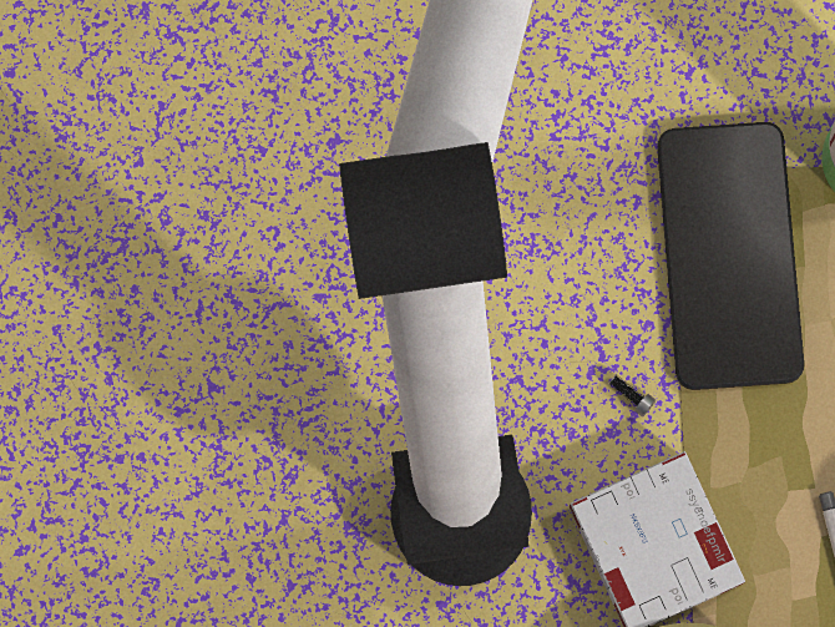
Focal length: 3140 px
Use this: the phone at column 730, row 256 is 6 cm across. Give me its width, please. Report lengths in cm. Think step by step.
True span = 6.0 cm, as given
There's nothing to calculate: the width is 6.0 cm.
